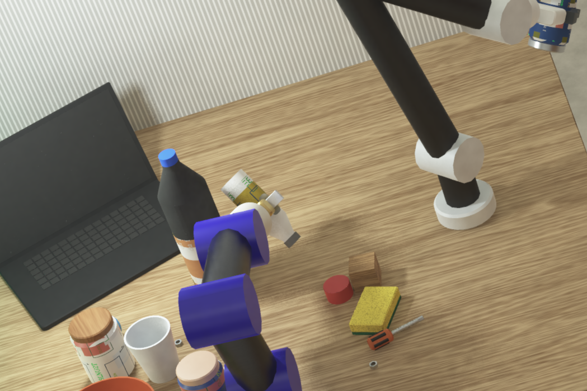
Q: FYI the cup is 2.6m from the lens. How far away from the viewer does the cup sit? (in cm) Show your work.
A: Depth = 260.0 cm (from the question)
No estimate is needed, so the answer is 260.0 cm.
